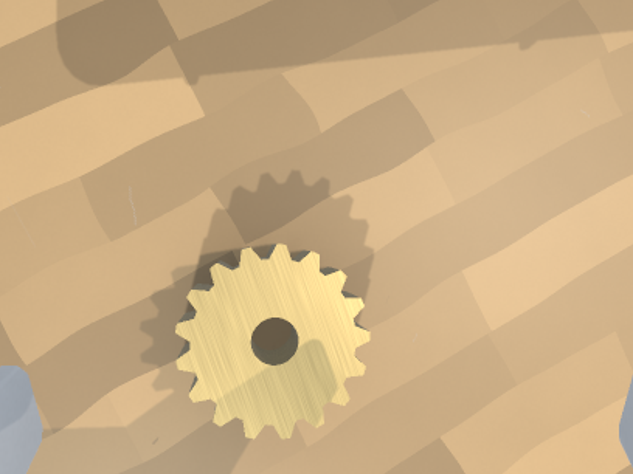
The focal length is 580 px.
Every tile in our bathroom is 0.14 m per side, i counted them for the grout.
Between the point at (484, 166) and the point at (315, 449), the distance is 0.091 m.
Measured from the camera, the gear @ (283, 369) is 0.136 m away.
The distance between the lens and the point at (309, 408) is 0.136 m.
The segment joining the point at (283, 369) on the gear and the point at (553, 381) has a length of 0.081 m.
